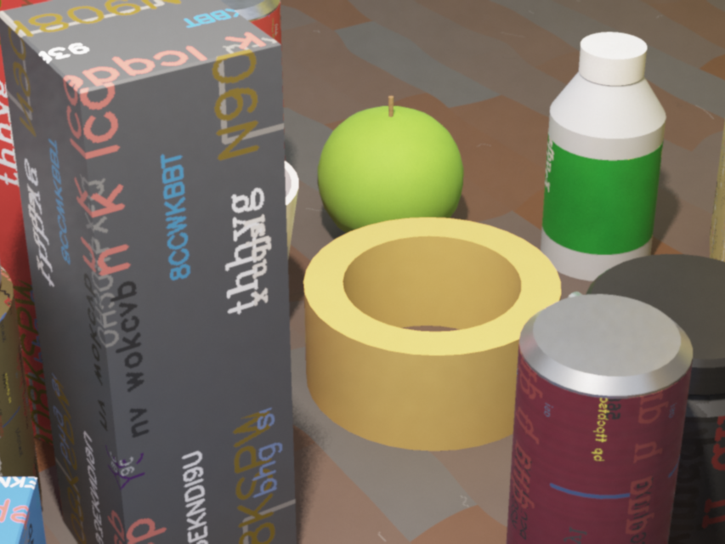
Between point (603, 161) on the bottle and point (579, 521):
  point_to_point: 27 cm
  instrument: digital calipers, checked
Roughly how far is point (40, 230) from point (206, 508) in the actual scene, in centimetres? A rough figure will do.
I get 11 cm.

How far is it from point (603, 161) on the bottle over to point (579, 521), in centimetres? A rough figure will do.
I get 27 cm.

